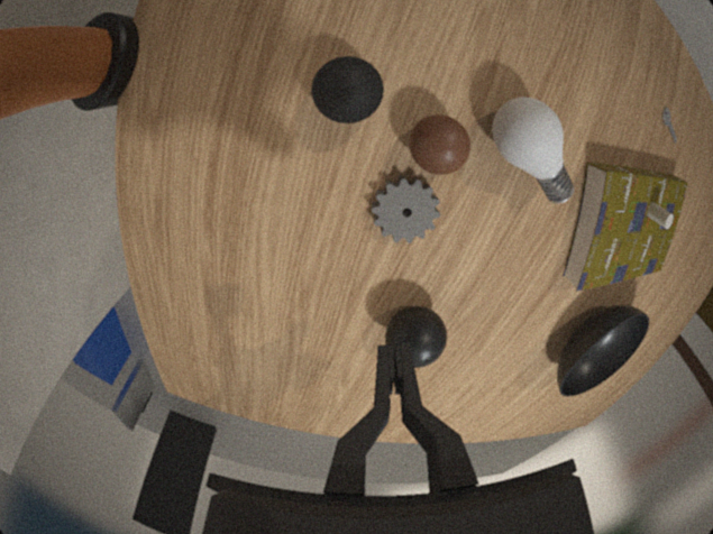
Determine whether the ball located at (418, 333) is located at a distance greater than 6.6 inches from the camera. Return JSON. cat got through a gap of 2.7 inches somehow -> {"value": true}
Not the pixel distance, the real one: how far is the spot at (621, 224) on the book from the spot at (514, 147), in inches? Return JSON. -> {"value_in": 6.3}
